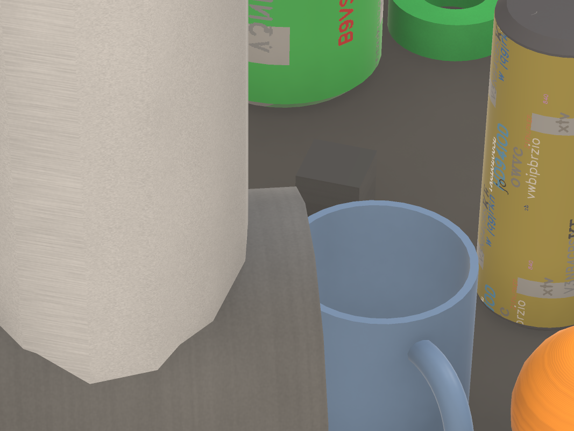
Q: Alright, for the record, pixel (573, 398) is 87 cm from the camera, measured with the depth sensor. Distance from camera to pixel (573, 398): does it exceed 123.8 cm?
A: no
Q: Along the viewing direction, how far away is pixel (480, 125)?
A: approximately 108.9 cm
